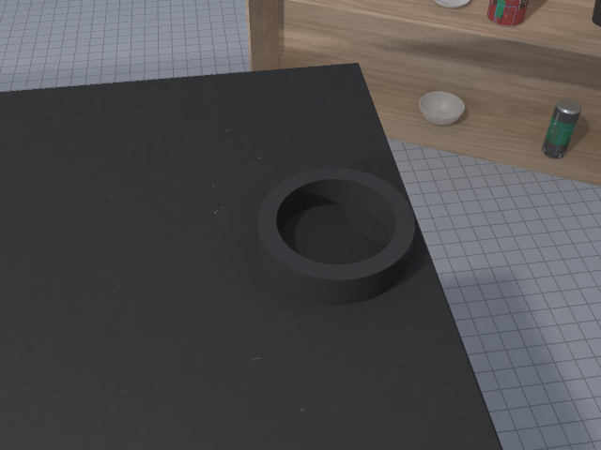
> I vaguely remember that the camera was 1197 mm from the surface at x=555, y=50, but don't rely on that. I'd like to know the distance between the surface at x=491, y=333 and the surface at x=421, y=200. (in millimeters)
around 355 millimeters
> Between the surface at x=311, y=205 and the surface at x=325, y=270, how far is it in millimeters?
around 81 millimeters
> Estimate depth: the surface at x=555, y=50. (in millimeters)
around 1530 millimeters
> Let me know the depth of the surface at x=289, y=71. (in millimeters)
around 599 millimeters
